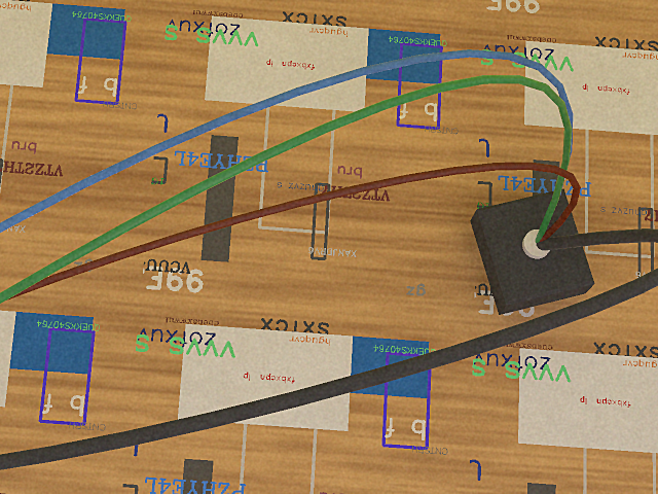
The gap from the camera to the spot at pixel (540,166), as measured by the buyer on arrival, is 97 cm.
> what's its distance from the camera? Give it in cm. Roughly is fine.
97 cm
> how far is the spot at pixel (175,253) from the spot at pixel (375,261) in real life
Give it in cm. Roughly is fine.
~15 cm
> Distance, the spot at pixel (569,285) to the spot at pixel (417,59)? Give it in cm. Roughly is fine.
~30 cm
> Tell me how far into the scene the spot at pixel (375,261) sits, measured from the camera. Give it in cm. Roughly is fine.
~114 cm
